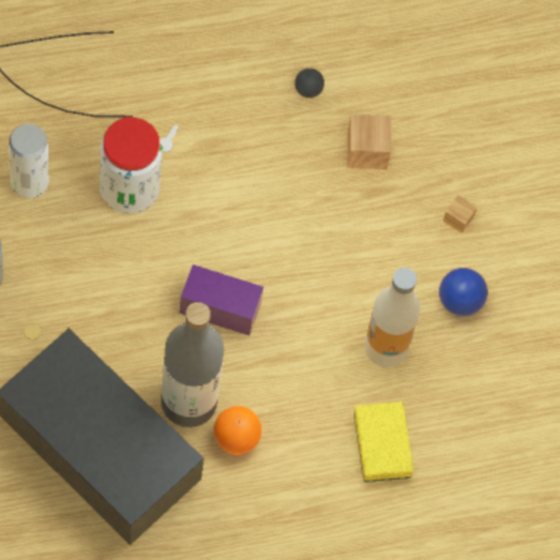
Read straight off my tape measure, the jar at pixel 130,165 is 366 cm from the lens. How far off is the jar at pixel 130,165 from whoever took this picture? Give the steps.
Depth ≈ 366.0 cm (given)
So the depth is 366.0 cm.
